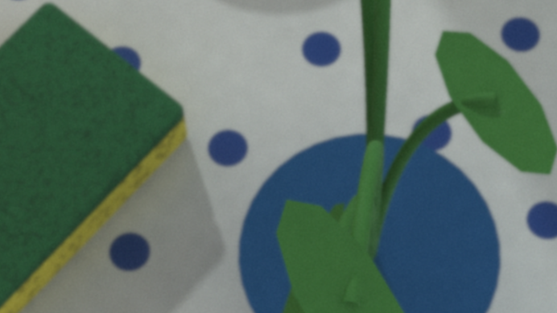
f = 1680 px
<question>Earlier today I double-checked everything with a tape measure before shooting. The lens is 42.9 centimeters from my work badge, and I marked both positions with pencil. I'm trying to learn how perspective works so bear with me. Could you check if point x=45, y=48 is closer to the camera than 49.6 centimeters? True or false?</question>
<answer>False.</answer>
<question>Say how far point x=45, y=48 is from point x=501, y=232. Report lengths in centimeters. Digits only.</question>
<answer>18.4</answer>
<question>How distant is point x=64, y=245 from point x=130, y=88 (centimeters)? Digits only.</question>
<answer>6.3</answer>
